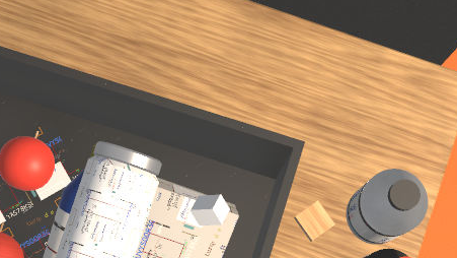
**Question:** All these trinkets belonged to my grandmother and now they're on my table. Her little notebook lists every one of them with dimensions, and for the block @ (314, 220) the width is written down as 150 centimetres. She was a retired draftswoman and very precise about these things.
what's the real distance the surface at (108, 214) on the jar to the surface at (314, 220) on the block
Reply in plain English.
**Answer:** Around 28.3 centimetres.

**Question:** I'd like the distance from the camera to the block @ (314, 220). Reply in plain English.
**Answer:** The camera is 131.6 centimetres from the block @ (314, 220).

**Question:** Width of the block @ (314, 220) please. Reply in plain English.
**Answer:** That 150 centimetres doesn't fit this picture. I'd estimate 3.3 centimetres.

